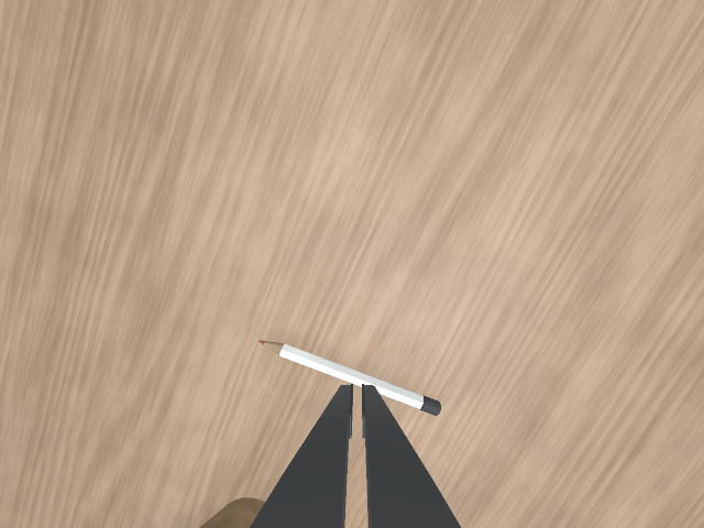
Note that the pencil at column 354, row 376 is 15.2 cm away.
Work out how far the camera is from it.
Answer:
15.2 cm
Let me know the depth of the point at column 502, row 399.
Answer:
15.7 cm
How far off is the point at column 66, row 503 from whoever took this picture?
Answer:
18.8 cm
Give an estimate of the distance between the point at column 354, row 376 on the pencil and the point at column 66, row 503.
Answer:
22.6 cm
